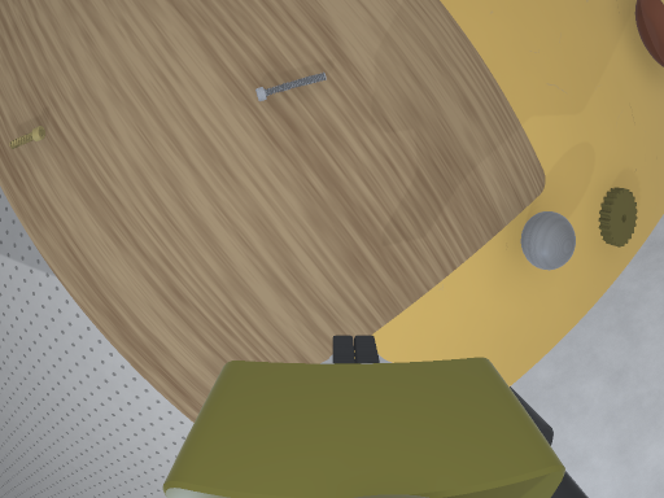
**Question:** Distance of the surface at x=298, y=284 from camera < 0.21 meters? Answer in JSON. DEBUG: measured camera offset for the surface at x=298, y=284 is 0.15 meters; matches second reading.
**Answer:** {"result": true}

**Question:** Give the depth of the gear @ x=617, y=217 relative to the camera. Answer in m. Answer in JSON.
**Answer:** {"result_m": 0.16}

